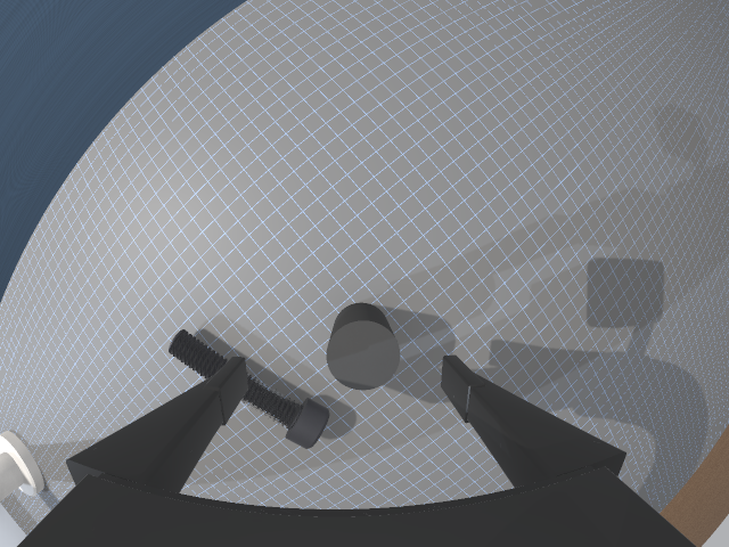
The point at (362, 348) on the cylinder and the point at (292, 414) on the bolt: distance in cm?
8

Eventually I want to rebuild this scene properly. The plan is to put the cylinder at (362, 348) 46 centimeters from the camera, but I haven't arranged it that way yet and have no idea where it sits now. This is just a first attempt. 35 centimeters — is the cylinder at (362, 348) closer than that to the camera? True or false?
true

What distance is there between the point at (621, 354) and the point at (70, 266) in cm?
47

